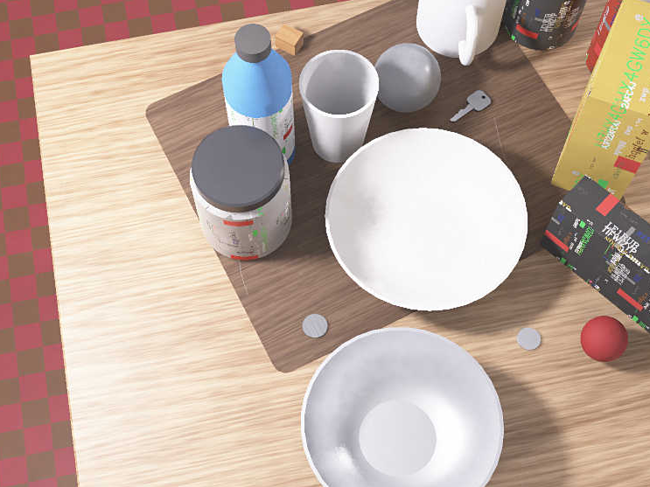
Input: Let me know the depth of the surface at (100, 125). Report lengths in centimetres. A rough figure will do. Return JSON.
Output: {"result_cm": 105}
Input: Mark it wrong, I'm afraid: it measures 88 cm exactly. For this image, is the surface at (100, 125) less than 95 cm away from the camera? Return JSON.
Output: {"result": true}
